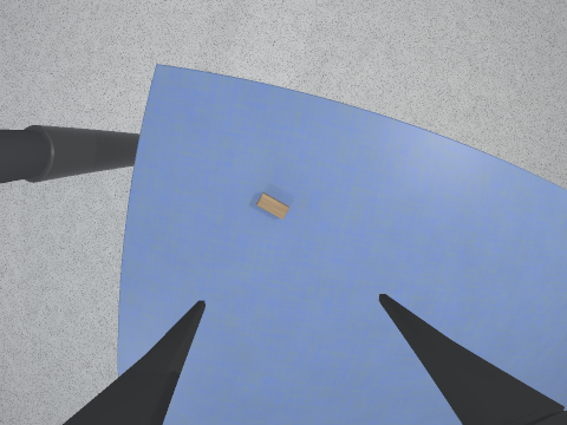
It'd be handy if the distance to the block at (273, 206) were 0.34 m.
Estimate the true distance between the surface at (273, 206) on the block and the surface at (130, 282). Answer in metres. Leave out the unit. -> 0.25
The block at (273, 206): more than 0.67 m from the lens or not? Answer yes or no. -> No.
